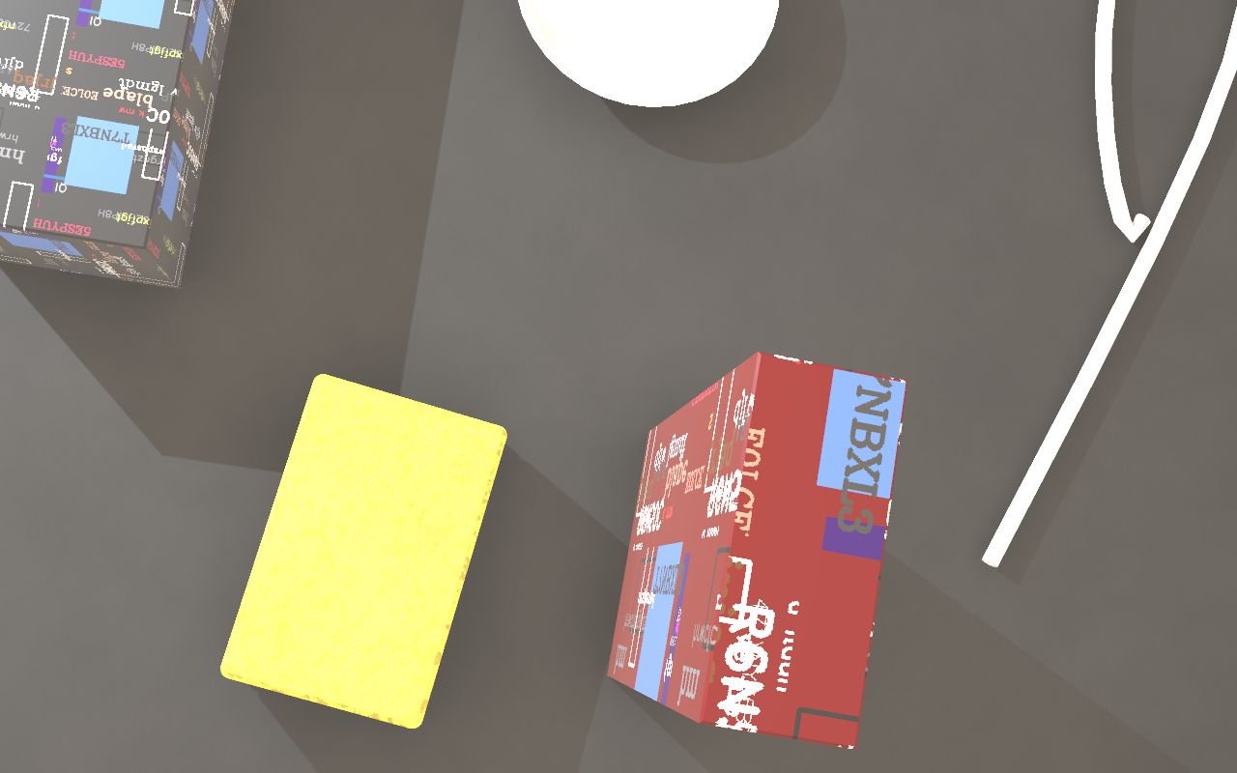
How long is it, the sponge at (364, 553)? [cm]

11.1 centimeters

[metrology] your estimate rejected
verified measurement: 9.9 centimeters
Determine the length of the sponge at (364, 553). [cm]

9.9 centimeters

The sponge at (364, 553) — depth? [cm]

43.9 centimeters

